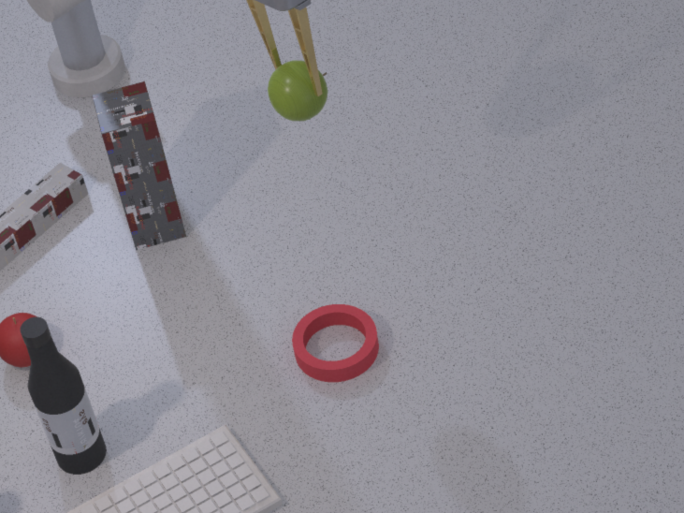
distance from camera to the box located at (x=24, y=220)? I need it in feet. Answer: 7 ft, roughly.
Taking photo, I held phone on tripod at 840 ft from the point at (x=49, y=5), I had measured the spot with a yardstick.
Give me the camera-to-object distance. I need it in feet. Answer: Roughly 8 ft. The 840 ft figure must have the wrong number or unit.
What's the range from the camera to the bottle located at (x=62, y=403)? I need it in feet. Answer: 6 ft, roughly.
